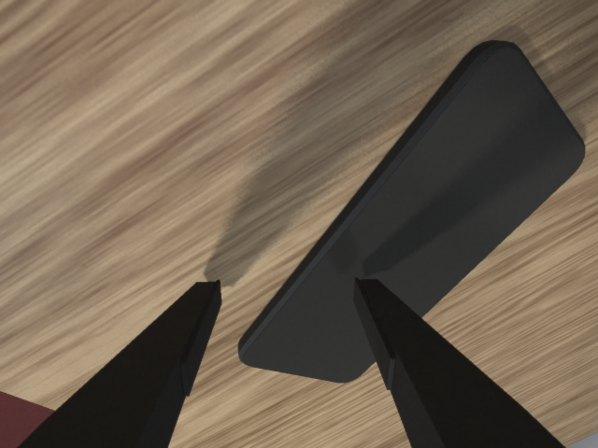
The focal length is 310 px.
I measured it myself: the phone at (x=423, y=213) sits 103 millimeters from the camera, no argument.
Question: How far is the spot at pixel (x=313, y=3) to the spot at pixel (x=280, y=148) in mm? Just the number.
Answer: 34

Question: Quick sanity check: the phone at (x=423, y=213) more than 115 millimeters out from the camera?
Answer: No.

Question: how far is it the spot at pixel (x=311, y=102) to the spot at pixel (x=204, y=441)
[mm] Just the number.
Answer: 171

